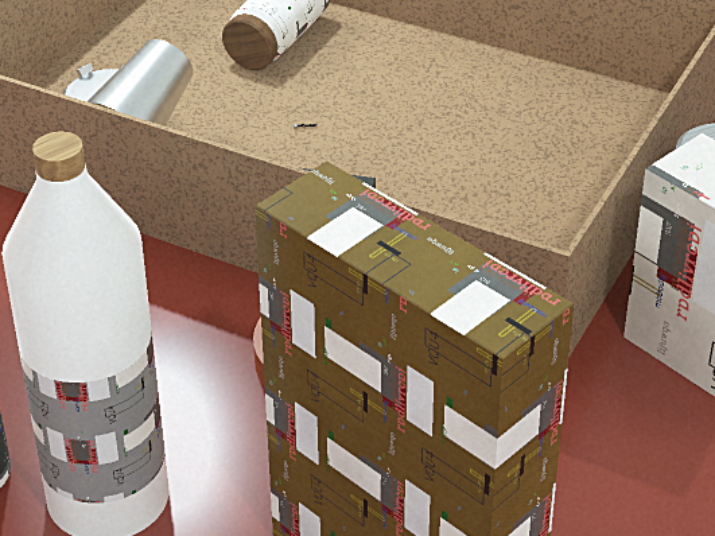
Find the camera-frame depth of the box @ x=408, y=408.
979 mm

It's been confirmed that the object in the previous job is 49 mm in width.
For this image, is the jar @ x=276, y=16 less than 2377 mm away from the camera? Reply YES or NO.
YES

